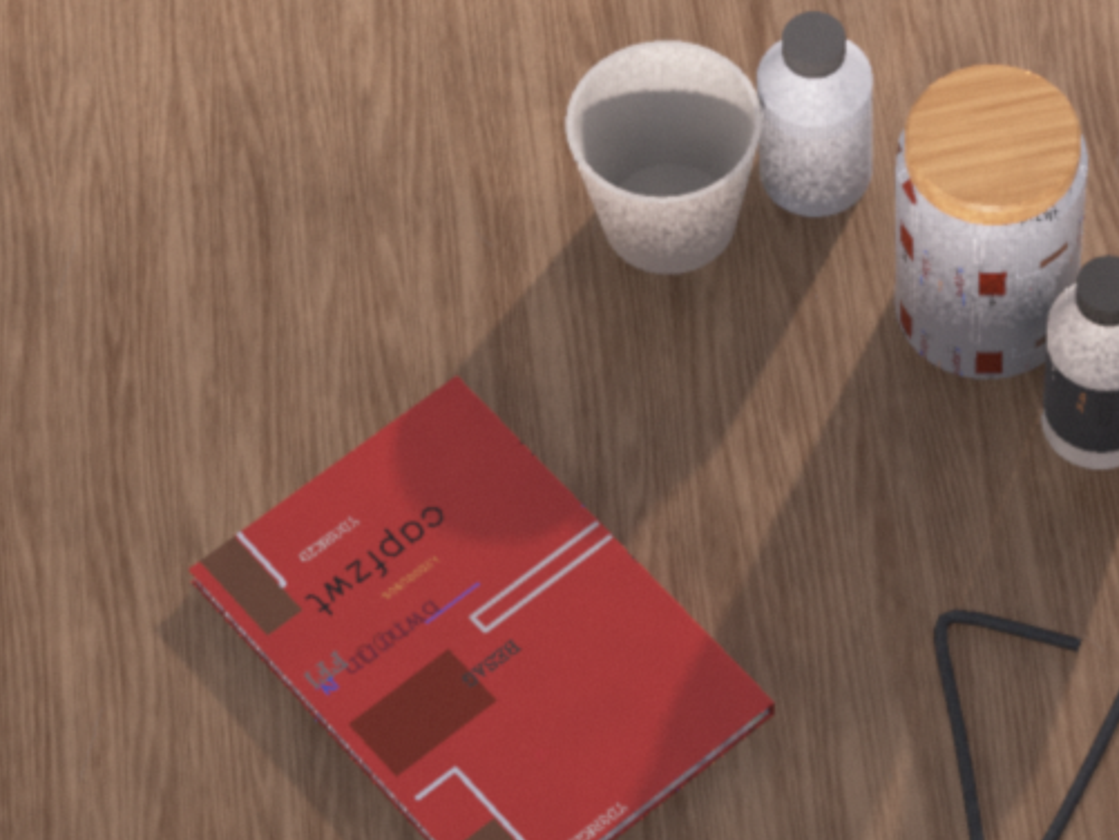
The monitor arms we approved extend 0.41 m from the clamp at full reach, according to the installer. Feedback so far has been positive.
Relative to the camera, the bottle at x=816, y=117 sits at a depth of 2.2 m.
